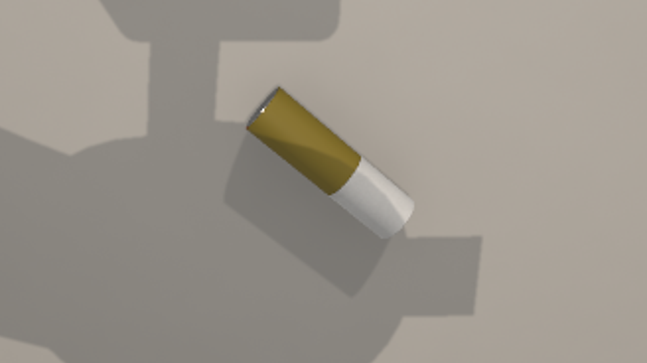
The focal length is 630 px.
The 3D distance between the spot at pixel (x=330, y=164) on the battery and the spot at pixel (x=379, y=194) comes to 16 millimeters.
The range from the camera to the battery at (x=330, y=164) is 168 millimeters.
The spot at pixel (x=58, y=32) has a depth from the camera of 171 millimeters.
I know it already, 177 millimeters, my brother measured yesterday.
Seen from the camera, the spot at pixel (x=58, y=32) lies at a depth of 177 millimeters.
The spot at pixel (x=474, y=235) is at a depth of 197 millimeters.
